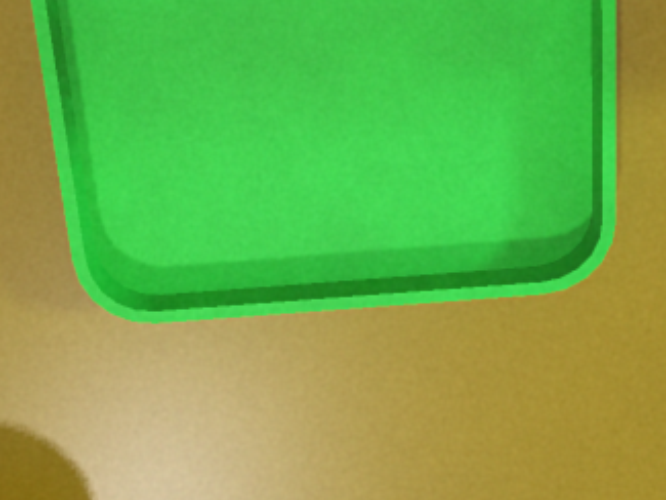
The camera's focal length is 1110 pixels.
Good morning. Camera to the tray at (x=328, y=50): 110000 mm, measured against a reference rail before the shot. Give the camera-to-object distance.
About 427 mm, going by the photo. Is 110000 mm a typo?
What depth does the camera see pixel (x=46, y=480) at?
Somewhere near 496 mm.
